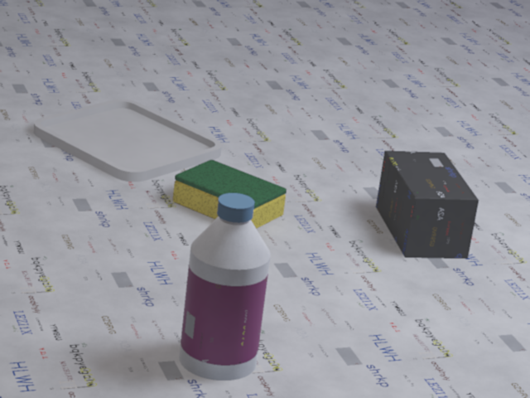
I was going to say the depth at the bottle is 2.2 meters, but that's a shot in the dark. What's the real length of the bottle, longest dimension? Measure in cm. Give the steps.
Distance ≈ 129.1 cm
Endpoints: (214, 380), (237, 193)
Size in the image = √((237 - 214)² + (380 - 193)²) = 188 px
Focal length ≈ 1540 px
True size = distance · size in the image / focal length = 129.1 · 188 / 1540 = 15.8 cm
